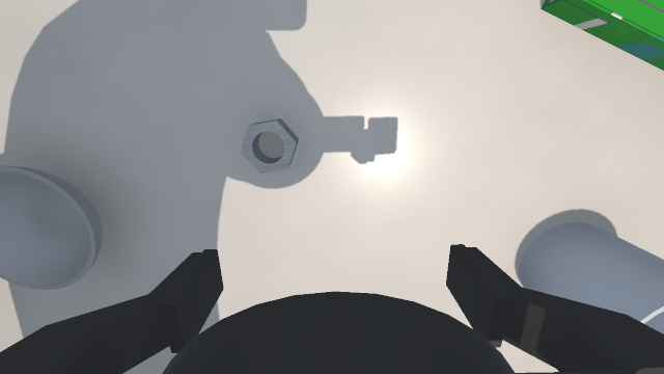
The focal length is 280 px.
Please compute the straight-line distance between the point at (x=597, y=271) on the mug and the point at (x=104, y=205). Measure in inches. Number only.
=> 13.4
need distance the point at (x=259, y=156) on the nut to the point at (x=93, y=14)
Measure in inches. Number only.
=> 5.2
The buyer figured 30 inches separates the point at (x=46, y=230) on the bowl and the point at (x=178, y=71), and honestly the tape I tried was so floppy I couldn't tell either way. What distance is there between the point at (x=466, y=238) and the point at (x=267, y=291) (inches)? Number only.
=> 6.6
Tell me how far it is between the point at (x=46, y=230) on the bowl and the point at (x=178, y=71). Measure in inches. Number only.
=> 6.4
